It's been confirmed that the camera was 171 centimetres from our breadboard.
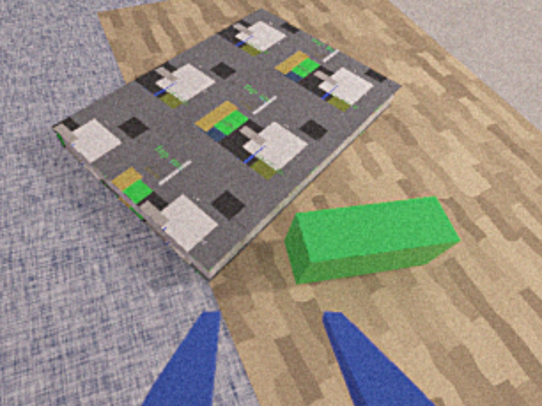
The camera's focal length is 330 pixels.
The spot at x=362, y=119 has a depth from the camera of 29 centimetres.
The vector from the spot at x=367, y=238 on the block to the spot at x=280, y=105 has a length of 14 centimetres.
